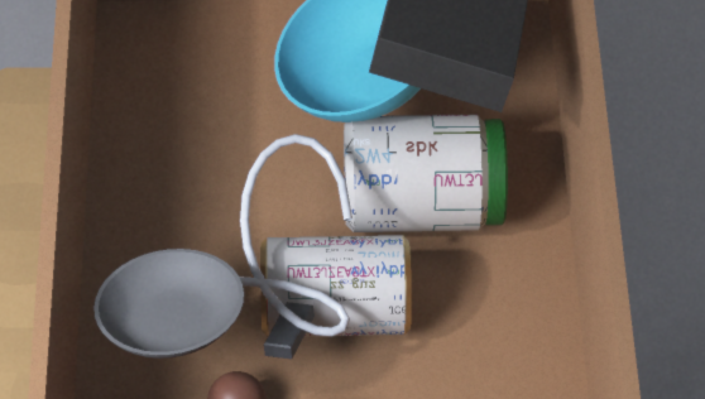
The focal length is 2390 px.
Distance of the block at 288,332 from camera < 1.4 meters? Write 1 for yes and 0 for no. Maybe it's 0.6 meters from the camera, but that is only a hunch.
0
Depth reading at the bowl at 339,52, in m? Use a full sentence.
The distance between the lens and the bowl at 339,52 is 1.9 meters.
